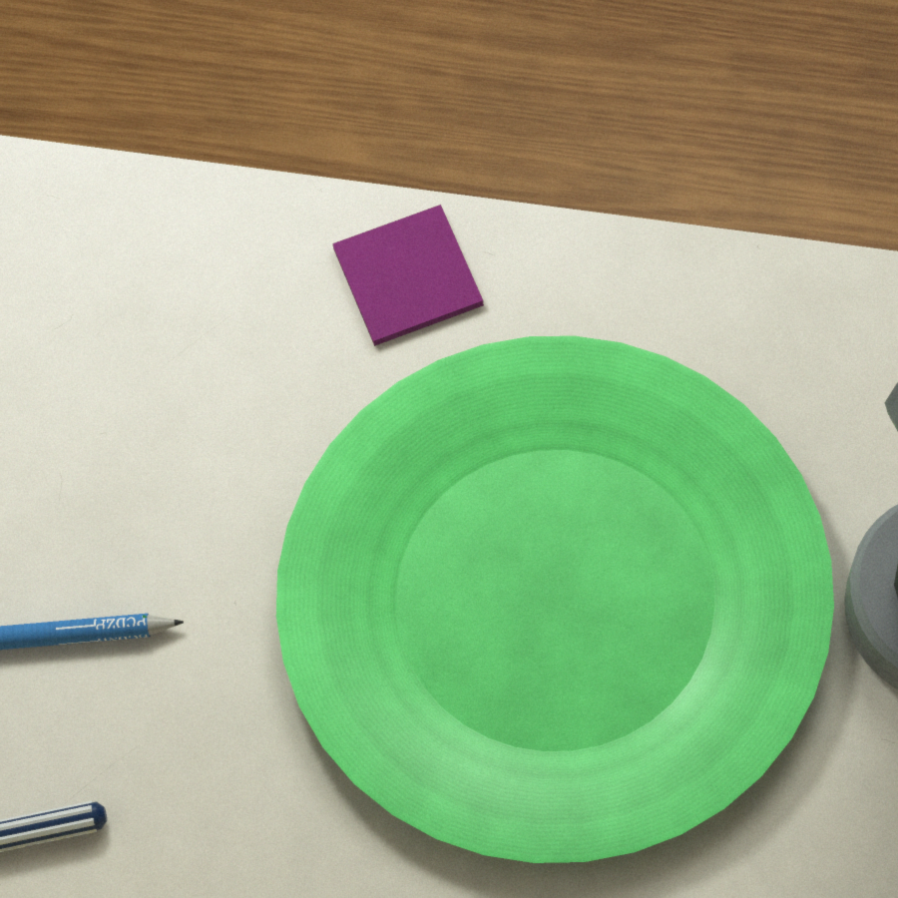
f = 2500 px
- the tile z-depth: 125 centimetres
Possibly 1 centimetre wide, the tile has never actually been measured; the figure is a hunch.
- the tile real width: 6 centimetres
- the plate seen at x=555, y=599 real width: 26 centimetres
